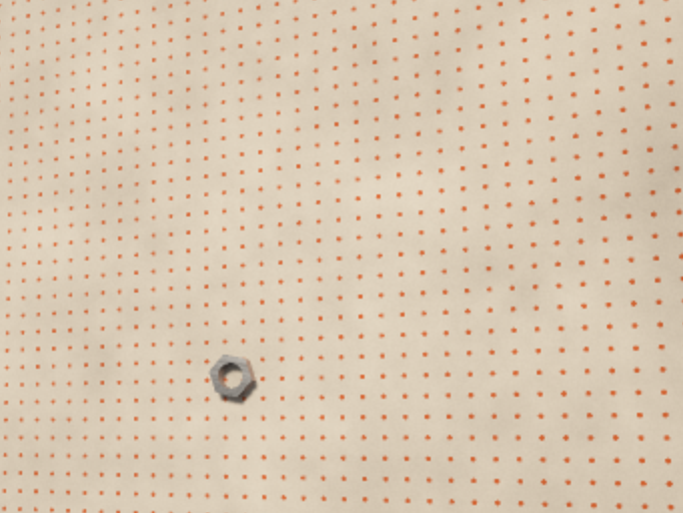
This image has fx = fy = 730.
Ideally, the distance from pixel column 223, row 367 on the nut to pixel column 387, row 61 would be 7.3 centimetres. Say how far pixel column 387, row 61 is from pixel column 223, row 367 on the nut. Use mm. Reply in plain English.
From pixel column 223, row 367 on the nut to pixel column 387, row 61 it is 141mm.
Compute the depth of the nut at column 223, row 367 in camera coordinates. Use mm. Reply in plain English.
The camera sees the nut at column 223, row 367 at a depth of 294mm.
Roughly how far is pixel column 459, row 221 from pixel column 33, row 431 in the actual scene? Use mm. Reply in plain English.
The vector from pixel column 459, row 221 to pixel column 33, row 431 has a length of 202mm.
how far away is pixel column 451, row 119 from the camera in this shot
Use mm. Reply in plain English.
Pixel column 451, row 119 is at a depth of 312mm.
